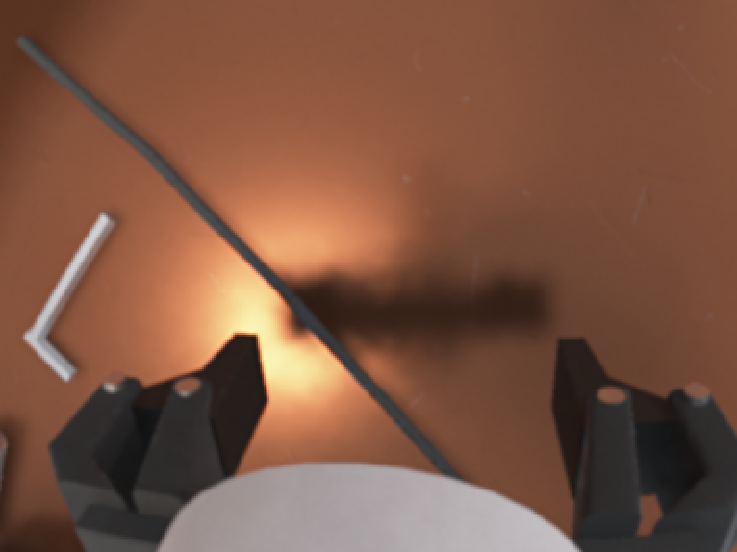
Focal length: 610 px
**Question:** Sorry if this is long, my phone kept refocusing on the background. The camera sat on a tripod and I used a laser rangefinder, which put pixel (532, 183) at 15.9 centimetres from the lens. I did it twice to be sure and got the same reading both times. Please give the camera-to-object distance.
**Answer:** 15.9 centimetres

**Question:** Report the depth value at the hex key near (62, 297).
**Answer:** around 17.2 centimetres

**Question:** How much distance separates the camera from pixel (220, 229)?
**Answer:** around 16.5 centimetres

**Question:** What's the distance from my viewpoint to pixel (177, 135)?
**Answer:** around 16.7 centimetres

